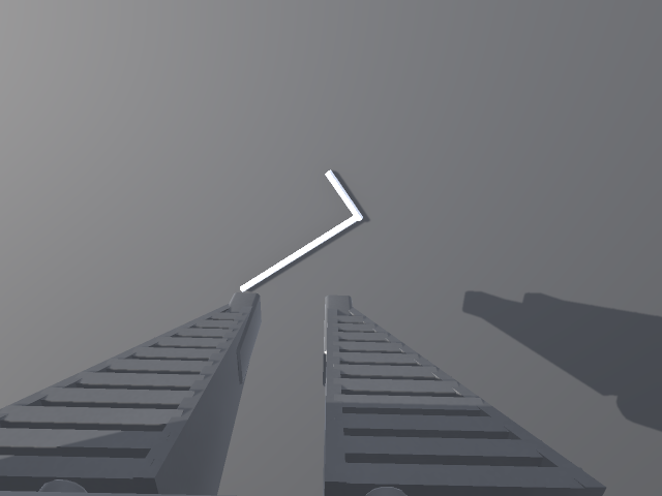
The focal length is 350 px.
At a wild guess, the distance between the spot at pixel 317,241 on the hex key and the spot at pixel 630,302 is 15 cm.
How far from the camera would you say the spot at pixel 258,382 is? 20 cm
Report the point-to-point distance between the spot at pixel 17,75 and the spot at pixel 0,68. 0.6 cm
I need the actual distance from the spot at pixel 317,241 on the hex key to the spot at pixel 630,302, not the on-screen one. 15.7 cm
